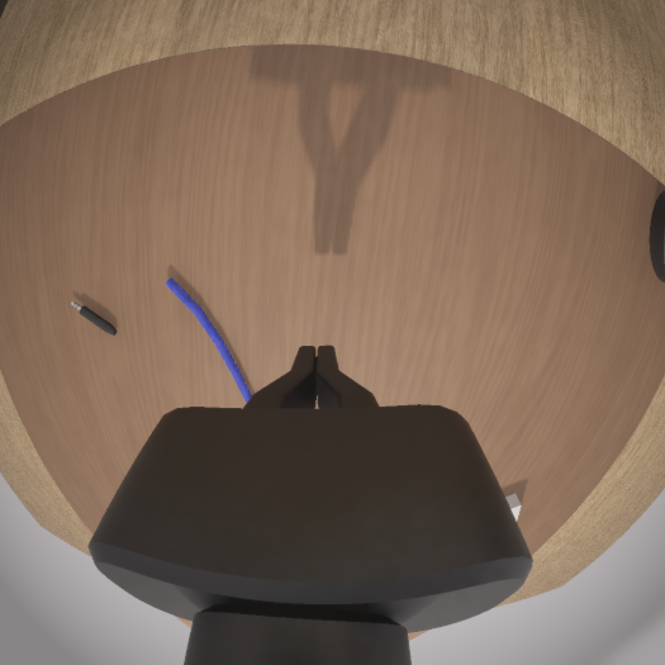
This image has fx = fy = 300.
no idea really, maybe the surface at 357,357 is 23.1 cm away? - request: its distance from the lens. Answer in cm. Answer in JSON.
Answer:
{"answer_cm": 19.7}
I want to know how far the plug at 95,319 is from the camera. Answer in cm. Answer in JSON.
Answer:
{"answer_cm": 18.5}
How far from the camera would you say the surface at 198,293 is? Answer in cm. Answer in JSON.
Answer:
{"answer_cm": 18.3}
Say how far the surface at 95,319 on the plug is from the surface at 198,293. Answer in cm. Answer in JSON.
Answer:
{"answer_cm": 9.7}
